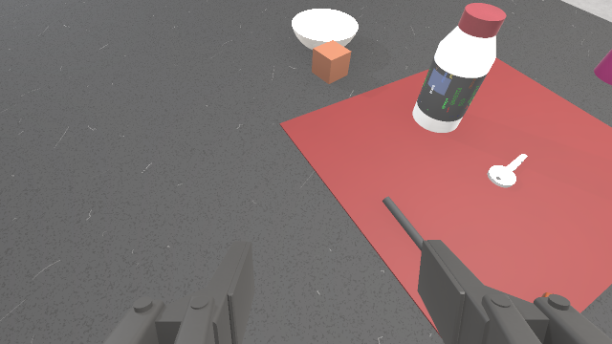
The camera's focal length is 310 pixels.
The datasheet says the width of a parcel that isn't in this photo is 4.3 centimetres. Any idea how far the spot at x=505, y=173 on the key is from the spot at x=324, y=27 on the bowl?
28.1 centimetres
